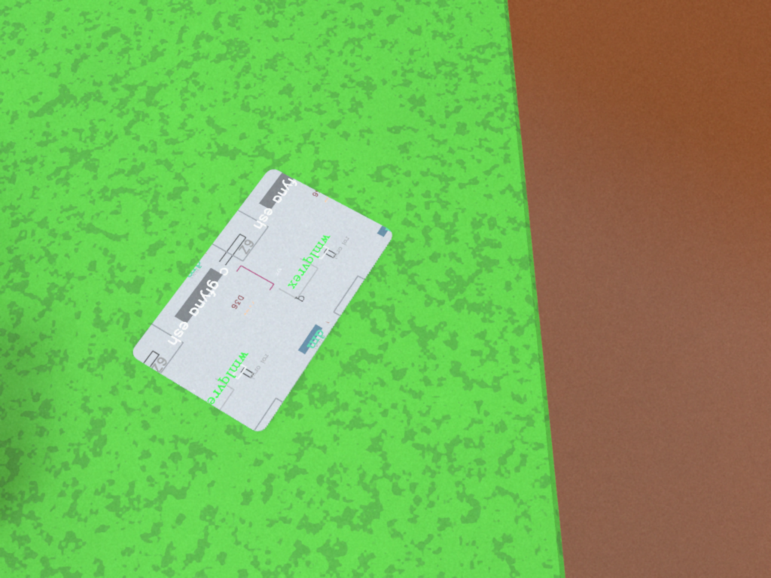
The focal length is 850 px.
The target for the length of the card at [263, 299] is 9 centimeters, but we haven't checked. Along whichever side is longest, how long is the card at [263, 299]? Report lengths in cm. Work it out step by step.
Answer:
Distance from the camera ≈ 29.9 cm
Opposite edges: (195, 394), (327, 196)
Size in the image = √((327 - 195)² + (394 - 196)²) = 238 px
True size = distance from the camera · size in the image / focal length = 29.9 · 238 / 850 = 8.4 cm
